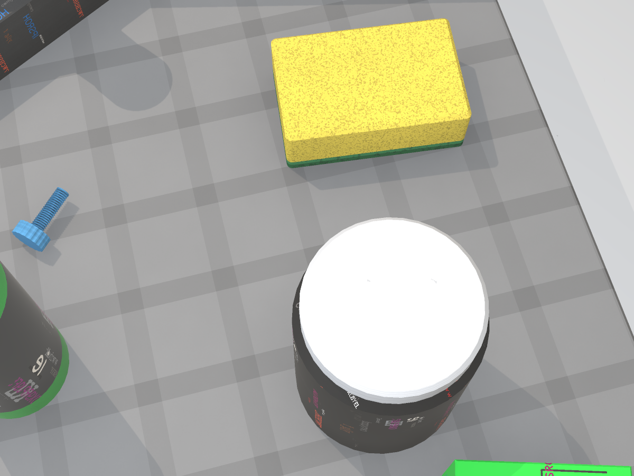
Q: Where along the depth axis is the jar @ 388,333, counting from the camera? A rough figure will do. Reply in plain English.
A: About 15in.
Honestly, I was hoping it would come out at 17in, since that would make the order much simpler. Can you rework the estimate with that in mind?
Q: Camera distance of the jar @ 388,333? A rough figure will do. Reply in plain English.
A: It's 15in away.
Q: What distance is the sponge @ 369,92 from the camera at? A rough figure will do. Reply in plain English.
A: Its depth is about 20in.
